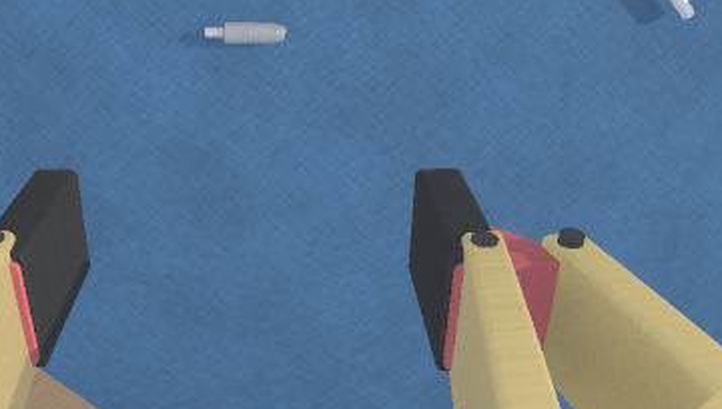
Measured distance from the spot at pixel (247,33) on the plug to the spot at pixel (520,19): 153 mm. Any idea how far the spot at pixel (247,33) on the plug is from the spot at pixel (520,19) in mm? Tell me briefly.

It's 153 mm.

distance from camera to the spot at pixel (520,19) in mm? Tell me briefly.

That's 392 mm.

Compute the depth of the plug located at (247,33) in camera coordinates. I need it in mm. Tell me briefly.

The camera is 370 mm from the plug located at (247,33).

